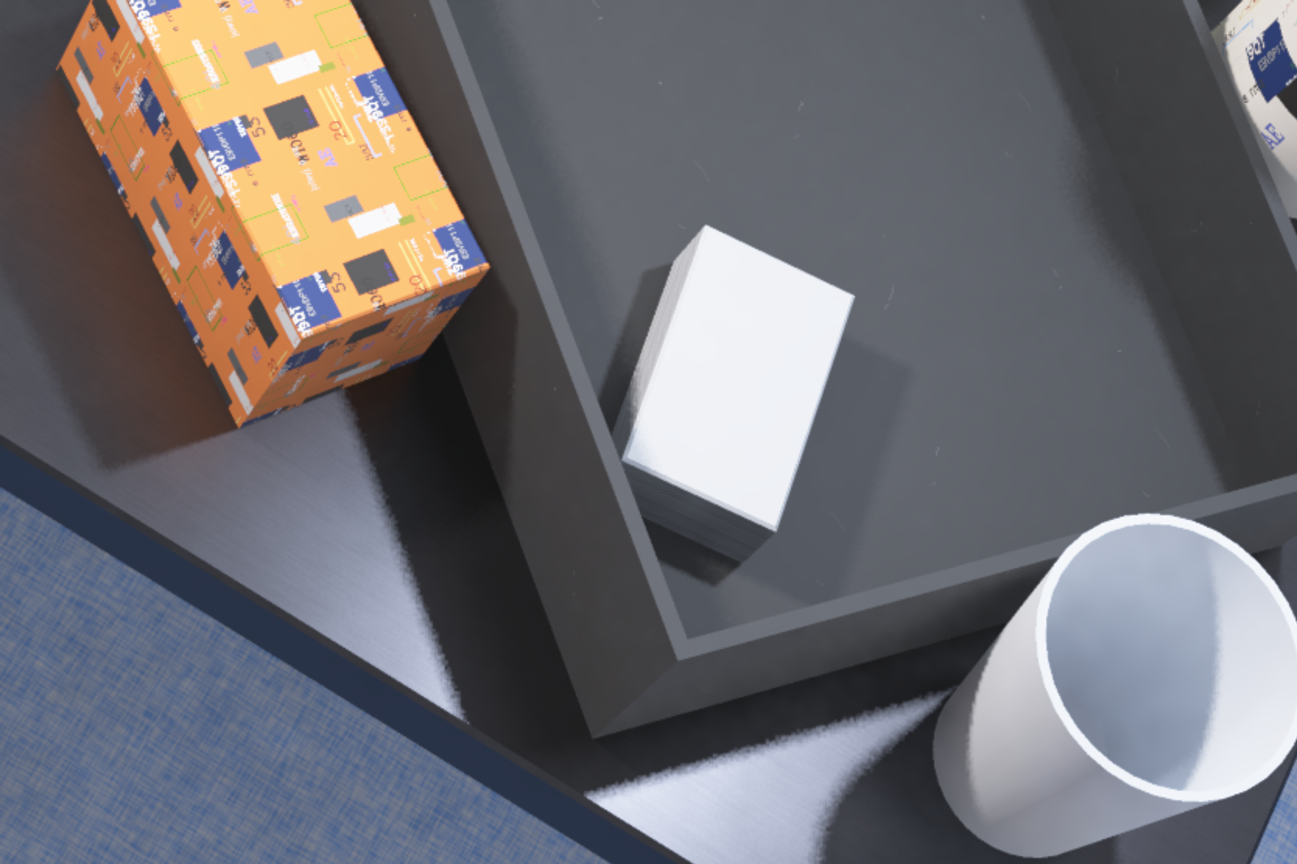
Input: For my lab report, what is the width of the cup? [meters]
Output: 0.08 metres
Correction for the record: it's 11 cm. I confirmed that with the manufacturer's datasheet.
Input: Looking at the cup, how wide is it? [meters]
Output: 0.11 metres
